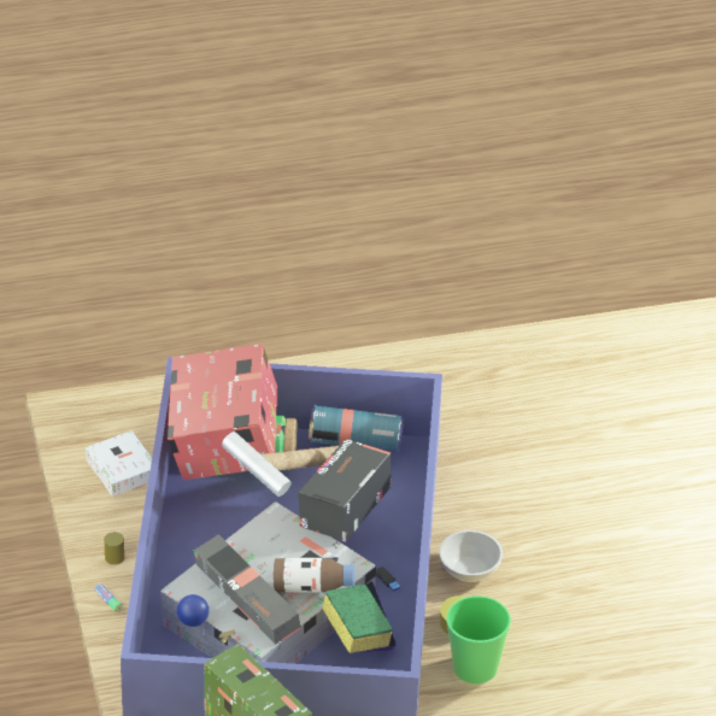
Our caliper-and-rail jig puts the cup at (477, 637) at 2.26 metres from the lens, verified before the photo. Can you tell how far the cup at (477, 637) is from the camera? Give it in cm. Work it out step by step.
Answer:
Depth ≈ 226.0 cm (from the question)
Answer: 226.0 cm
